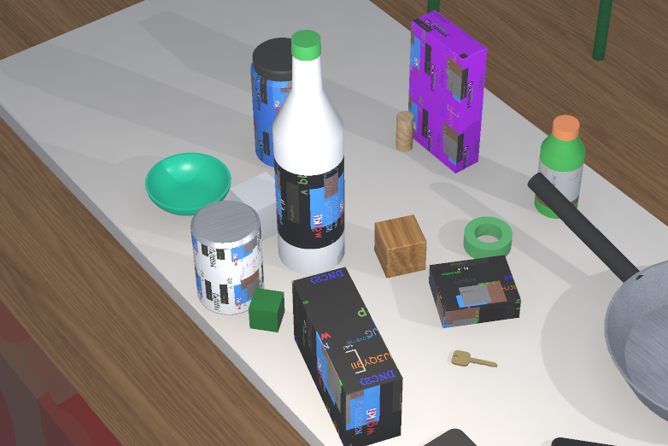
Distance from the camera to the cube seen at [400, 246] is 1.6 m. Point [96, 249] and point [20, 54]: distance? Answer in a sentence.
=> It comes to 0.96 m.
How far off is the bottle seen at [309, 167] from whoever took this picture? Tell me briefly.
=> Depth: 1.53 m.
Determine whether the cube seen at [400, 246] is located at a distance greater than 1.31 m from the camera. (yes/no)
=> yes
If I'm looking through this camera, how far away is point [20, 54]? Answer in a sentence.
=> That's 1.92 m.
